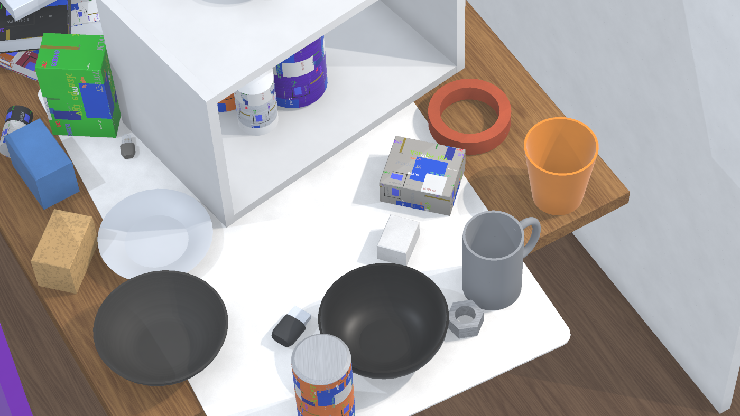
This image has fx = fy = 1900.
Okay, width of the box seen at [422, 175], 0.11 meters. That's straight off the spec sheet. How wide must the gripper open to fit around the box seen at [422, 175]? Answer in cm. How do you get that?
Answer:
Real size = 11.0 cm (given)
There's nothing to calculate: the width is 11.0 cm.
